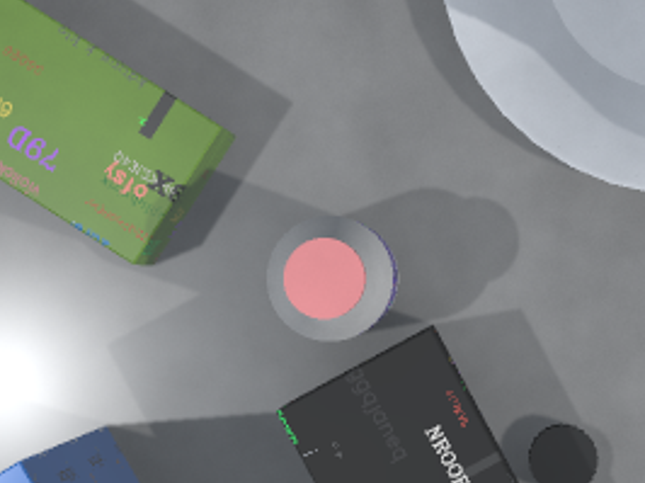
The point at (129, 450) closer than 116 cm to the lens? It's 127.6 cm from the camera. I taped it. No
